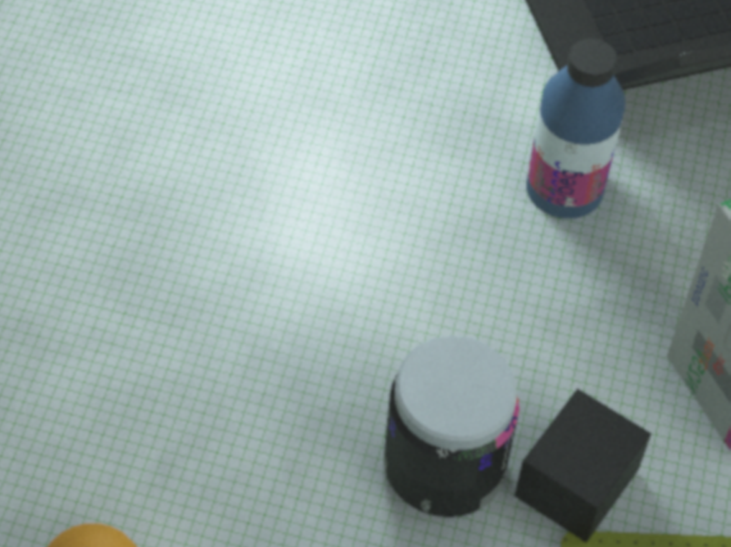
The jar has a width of 2.9 inches.
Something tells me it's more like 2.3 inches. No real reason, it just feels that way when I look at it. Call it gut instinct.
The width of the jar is 2.9 inches.
